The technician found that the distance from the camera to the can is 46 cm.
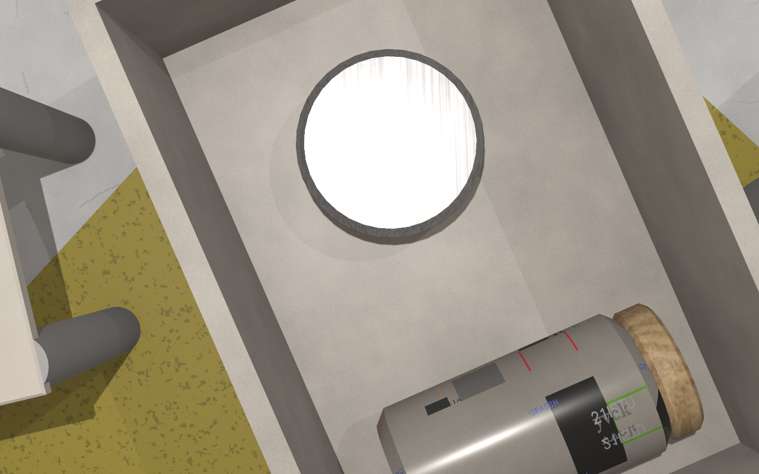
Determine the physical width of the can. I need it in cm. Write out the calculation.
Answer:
Distance from the camera ≈ 46.0 cm (from the question)
Edge pixels: (296, 143), (484, 143)
Size in the image = 484 − 296 = 188 px
Focal length ≈ 1020 px
Real size = distance from the camera × size in the image ÷ focal length = 46.0 × 188 ÷ 1020 = 8.5 cm
